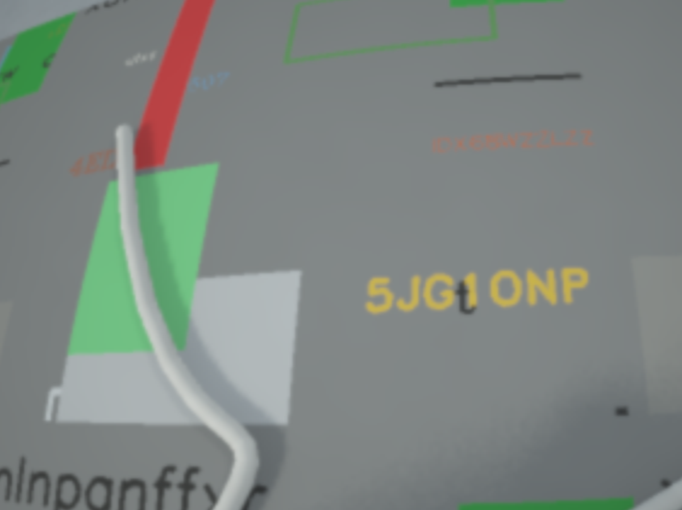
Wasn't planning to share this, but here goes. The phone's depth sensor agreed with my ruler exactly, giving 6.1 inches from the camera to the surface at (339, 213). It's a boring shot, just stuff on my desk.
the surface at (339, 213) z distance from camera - 6.1 inches
